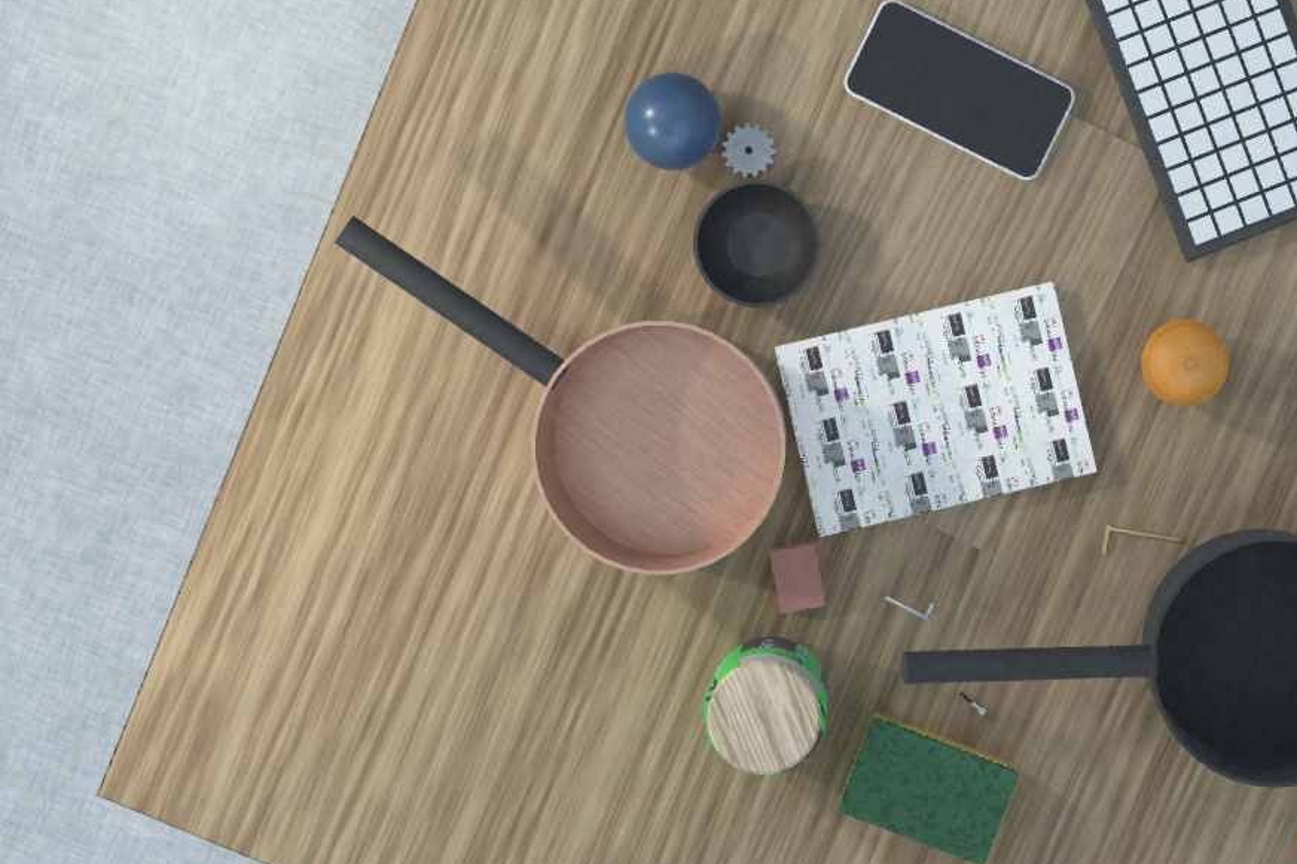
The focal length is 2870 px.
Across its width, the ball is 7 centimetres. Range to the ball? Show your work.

Physical size = 7.0 cm (given)
Edge pixels: (623, 121), (720, 121)
Size in the image = 720 − 623 = 97 px
Distance from the camera = focal length × physical size ÷ size in the image = 2870 × 7.0 ÷ 97 = 207.1 cm
